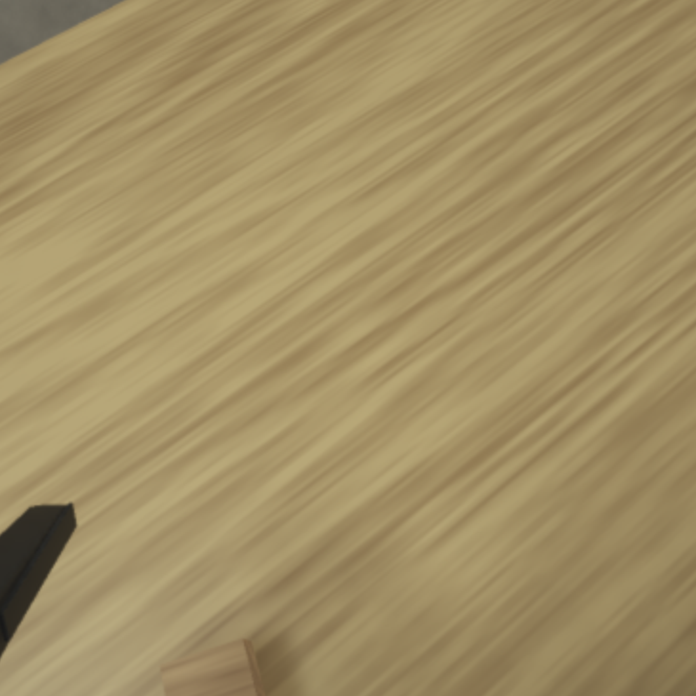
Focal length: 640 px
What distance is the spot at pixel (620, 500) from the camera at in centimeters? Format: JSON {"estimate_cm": 18.2}
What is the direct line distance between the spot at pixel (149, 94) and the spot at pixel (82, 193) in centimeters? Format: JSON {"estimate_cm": 5.3}
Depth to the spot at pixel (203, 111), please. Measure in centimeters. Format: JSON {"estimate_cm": 24.8}
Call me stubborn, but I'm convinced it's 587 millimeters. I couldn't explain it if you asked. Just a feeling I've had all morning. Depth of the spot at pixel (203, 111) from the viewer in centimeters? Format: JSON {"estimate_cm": 24.8}
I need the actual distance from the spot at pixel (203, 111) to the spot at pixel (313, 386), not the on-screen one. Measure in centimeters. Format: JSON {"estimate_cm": 12.4}
